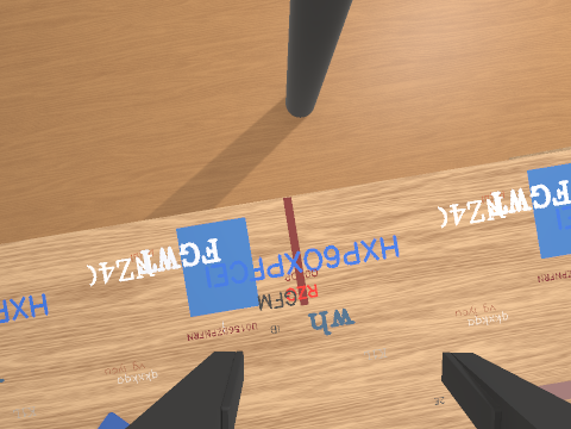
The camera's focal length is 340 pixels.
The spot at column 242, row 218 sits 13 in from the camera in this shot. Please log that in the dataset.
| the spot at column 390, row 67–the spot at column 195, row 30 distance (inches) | 32.7 |
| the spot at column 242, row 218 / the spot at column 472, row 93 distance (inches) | 57.8 |
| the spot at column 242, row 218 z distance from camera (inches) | 13 |
